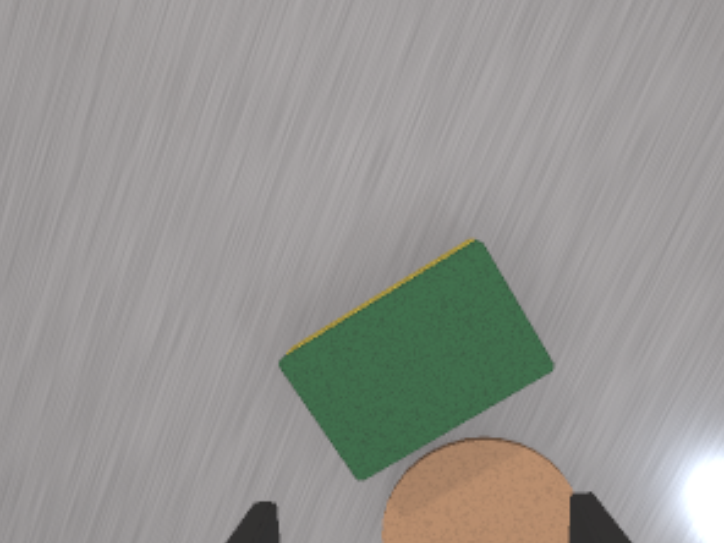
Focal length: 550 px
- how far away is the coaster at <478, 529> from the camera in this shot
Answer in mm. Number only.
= 262
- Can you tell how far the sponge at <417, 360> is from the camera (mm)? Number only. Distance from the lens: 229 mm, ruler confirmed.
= 229
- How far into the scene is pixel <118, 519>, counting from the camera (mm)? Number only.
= 280
